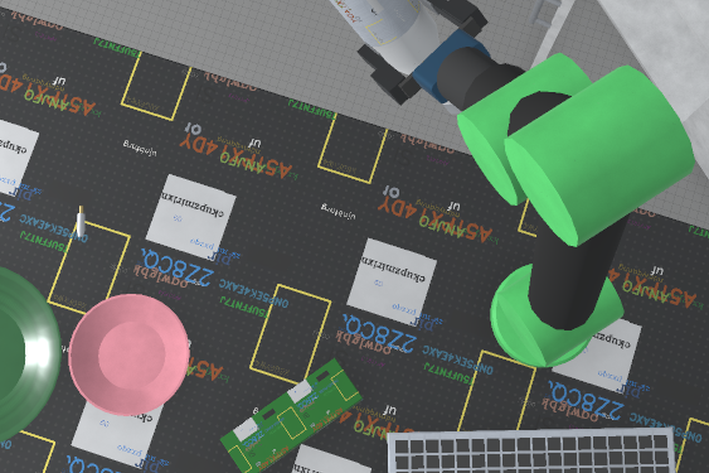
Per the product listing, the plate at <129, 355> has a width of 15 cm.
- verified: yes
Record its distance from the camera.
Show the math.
Real size ≈ 15.0 cm (your figure)
Opposite edges: (68, 355), (188, 355)
Apparent size = 188 − 68 = 120 px
Focal length ≈ 1240 px
Distance = focal length × real size ÷ apparent size = 1240 × 15.0 ÷ 120 = 155.0 cm
